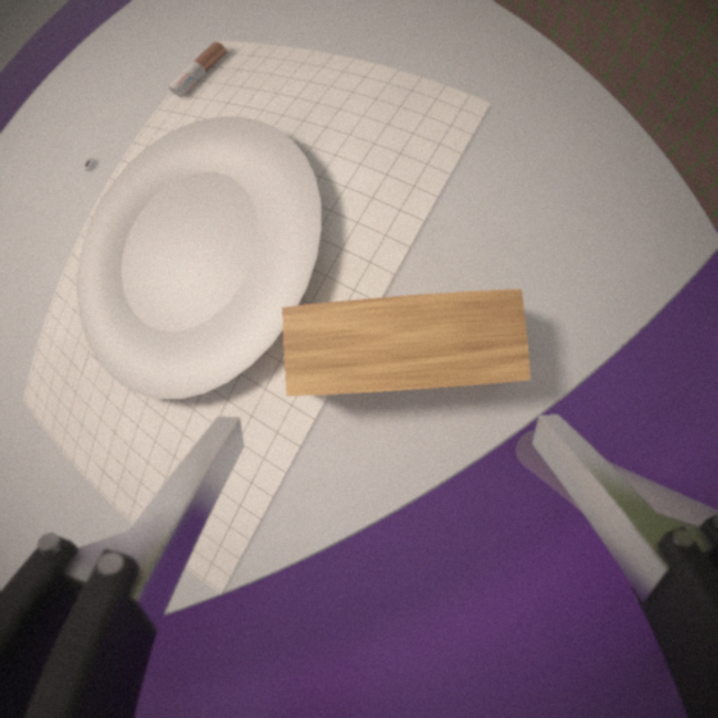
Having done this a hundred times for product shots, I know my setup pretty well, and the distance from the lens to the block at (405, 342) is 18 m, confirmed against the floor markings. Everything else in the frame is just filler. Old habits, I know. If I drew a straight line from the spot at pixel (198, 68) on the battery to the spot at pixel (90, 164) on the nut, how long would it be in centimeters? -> 14.5 centimeters
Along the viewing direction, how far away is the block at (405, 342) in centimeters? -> That 18 m doesn't fit this picture. I'd estimate 17.8 centimeters.
